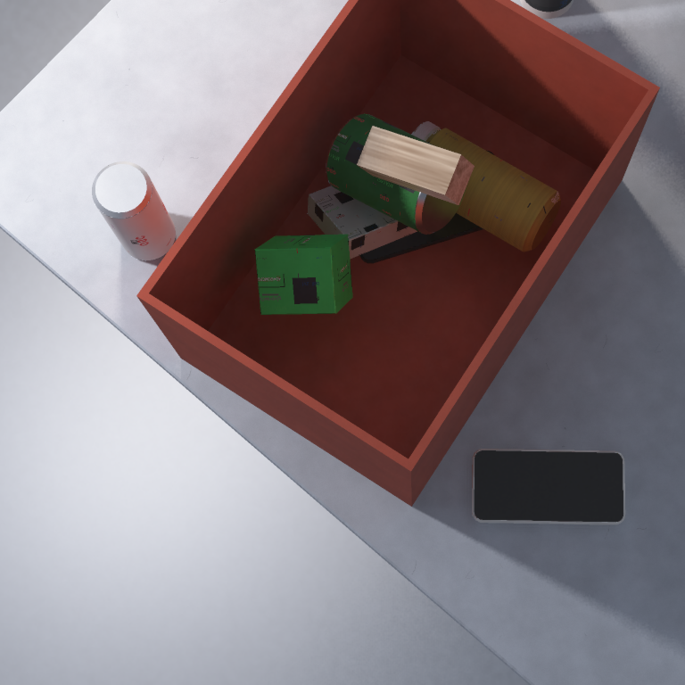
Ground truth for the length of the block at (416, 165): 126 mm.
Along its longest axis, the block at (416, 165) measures 126 mm.
